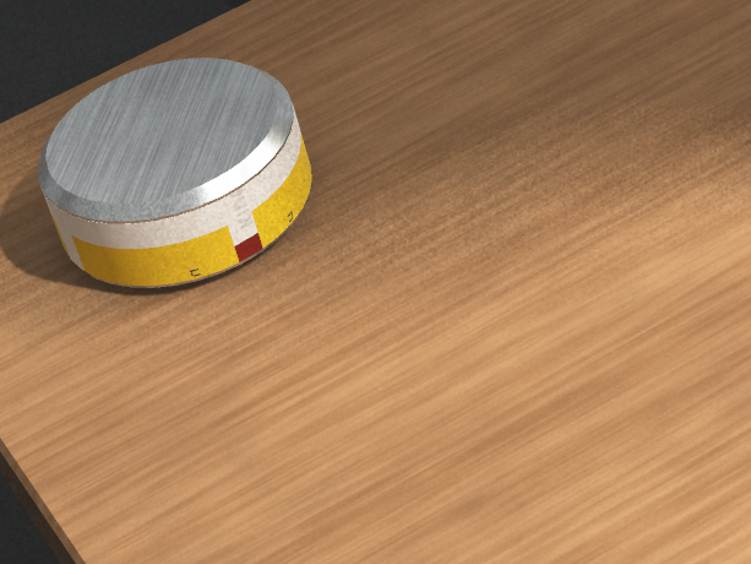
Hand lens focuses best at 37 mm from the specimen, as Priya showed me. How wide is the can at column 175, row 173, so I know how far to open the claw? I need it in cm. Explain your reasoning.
Distance: about 70.3 cm
Edge pixels: (51, 215), (300, 132)
Size in pixels = sqrt((300 - 51)^2 + (215 - 132)^2) = 262 px
Focal length: about 2230 px
Real size = distance * size in pixels / focal length = 70.3 * 262 / 2230 = 8.3 cm
